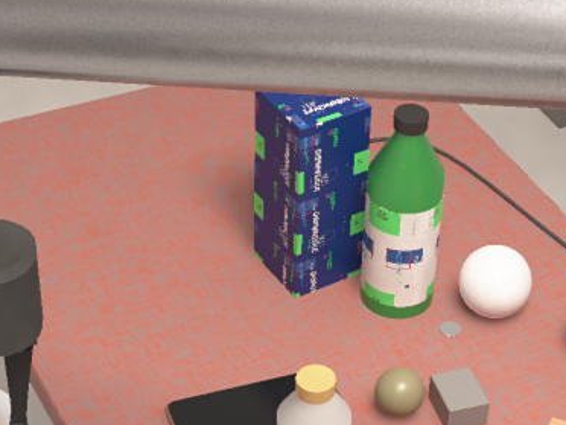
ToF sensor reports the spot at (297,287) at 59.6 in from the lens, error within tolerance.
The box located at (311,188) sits 57.1 in from the camera.
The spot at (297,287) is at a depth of 59.6 in.
